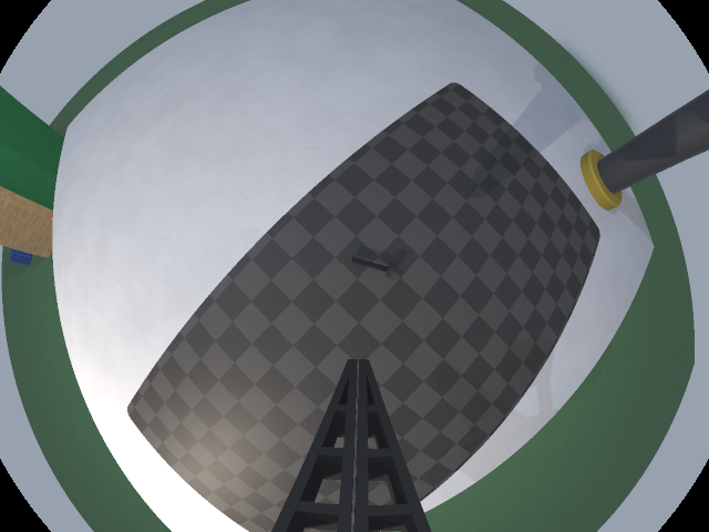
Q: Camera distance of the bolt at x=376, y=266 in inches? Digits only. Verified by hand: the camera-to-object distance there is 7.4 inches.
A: 7.4
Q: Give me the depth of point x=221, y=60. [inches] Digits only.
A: 9.2
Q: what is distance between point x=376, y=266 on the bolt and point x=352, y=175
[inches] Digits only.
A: 3.3
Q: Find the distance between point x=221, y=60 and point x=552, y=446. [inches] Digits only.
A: 86.1
